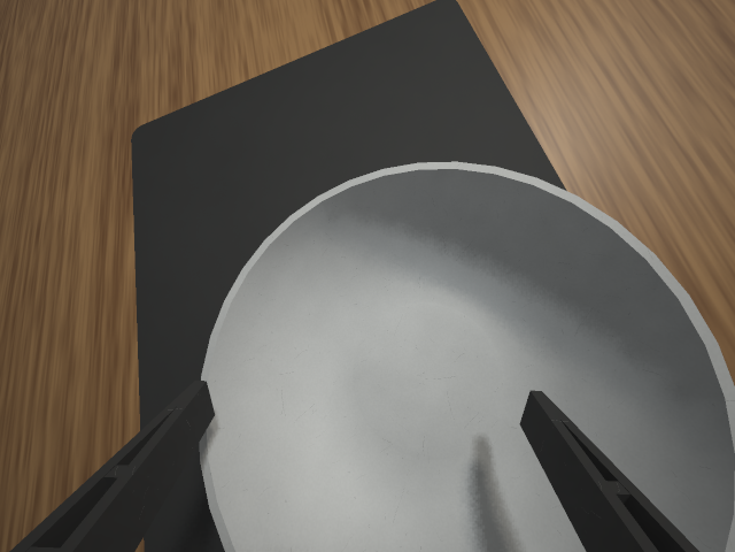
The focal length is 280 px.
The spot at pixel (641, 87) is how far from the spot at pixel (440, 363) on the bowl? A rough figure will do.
~0.17 m
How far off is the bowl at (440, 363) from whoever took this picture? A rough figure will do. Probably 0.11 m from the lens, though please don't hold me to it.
~0.12 m
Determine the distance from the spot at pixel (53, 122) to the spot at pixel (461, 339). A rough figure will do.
~0.33 m
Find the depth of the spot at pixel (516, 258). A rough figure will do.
~0.11 m
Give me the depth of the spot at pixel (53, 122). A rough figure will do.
~0.22 m
